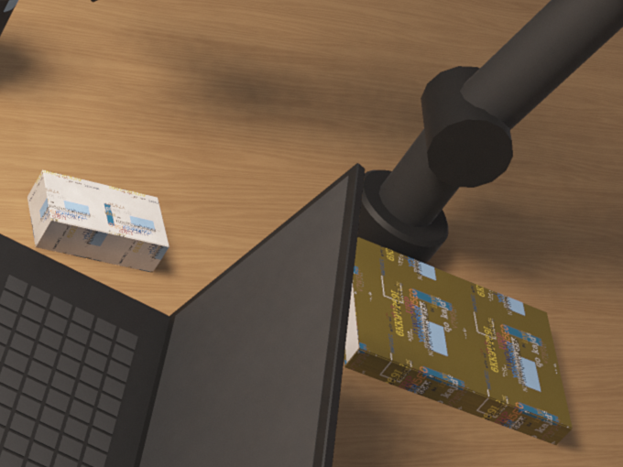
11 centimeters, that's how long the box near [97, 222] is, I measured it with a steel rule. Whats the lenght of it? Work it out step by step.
Actual size ≈ 11.0 cm (your figure)
No estimate is needed, so the answer is 11.0 cm.
